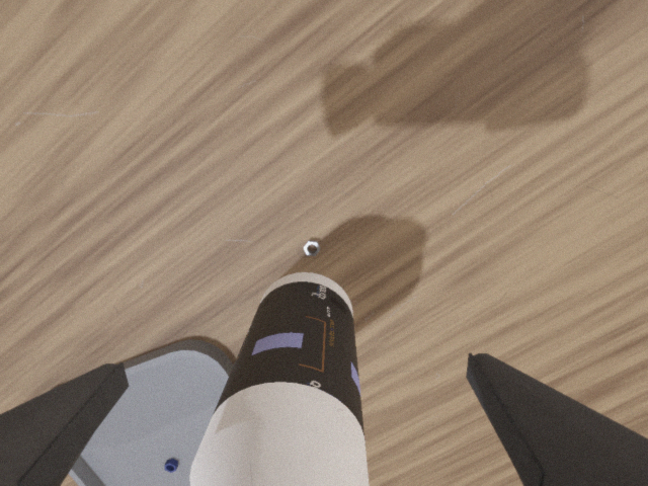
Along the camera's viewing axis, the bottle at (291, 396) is 13.4 cm out.
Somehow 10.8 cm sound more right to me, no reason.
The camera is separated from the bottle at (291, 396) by 13.4 cm.
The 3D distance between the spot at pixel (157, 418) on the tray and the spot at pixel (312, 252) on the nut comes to 19.4 cm.
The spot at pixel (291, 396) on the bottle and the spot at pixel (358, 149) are 14.8 cm apart.
